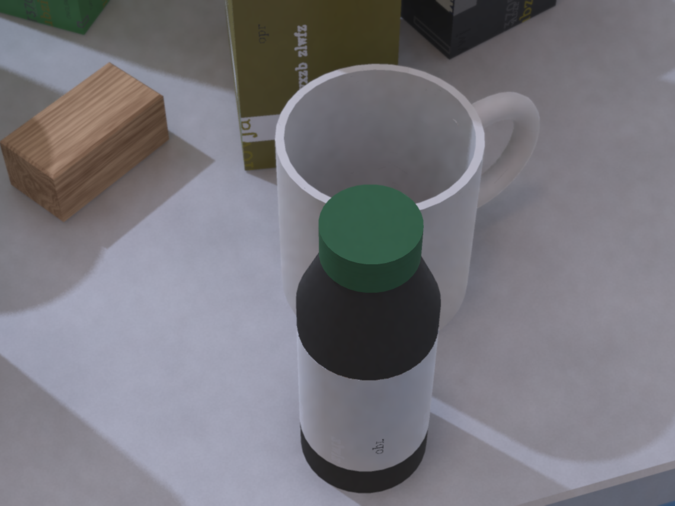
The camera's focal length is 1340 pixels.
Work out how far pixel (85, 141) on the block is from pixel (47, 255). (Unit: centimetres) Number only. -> 4.7
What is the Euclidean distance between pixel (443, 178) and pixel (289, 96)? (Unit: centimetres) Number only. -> 6.9
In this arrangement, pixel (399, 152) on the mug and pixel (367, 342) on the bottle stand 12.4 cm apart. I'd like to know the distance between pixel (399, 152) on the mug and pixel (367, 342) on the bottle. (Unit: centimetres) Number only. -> 12.4
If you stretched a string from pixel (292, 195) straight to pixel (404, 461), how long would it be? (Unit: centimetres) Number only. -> 8.9
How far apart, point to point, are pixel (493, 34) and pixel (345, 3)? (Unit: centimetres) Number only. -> 12
